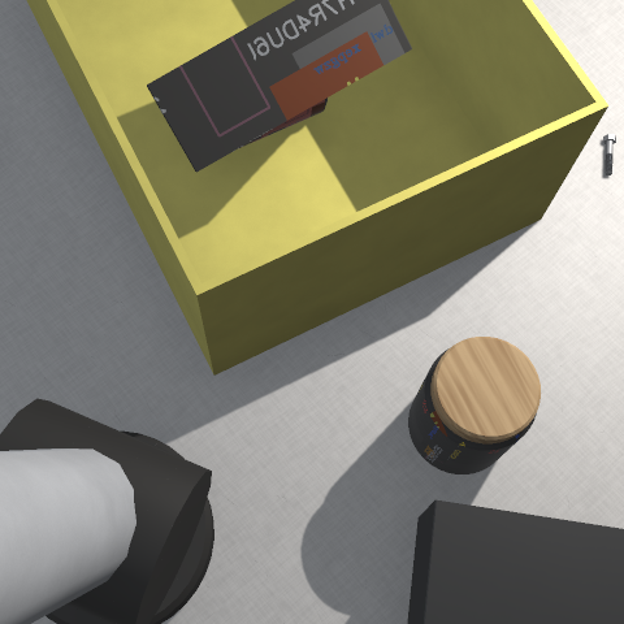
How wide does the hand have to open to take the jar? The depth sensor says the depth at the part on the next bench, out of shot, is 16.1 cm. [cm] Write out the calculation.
Distance from the camera ≈ 62.0 cm
Opposite edges: (424, 379), (524, 432)
Apparent size = √((524 − 424)² + (432 − 379)²) = 113 px
Focal length ≈ 940 px
Physical size = distance from the camera × apparent size / focal length = 62.0 × 113 / 940 = 7.5 cm
